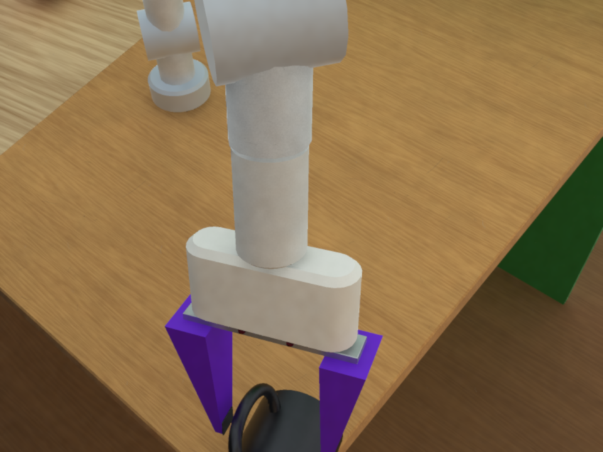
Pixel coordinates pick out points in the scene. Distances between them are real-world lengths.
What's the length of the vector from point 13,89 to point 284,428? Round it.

66 centimetres

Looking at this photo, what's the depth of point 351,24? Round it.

103 centimetres

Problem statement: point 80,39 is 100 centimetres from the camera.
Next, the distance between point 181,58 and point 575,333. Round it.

121 centimetres

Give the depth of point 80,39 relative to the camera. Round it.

100 centimetres

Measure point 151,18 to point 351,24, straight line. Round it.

33 centimetres

